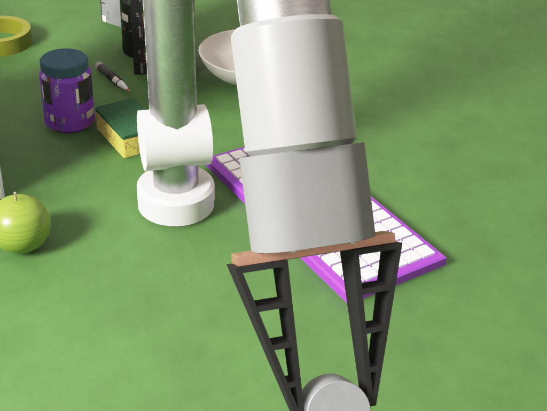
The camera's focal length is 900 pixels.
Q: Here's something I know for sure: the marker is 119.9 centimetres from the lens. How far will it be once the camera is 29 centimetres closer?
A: Going by the figure you gave, it's 90.9 centimetres.
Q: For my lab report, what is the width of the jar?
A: 5.9 centimetres wide.
